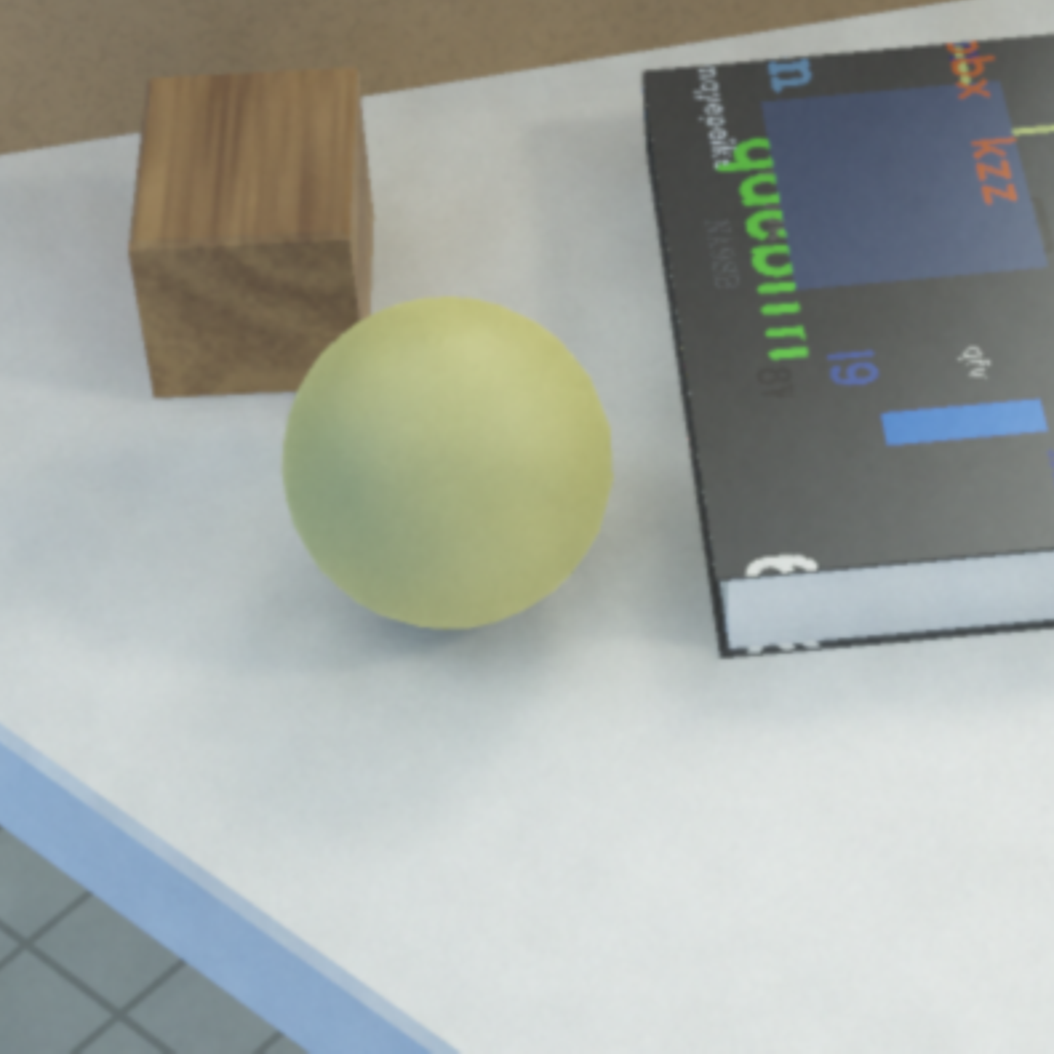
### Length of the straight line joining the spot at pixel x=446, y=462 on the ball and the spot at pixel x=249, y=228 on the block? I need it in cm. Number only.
8.3

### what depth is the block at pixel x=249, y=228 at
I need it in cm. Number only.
67.6

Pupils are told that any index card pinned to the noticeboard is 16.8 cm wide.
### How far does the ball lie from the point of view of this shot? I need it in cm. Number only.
61.5

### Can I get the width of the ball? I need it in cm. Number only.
5.5

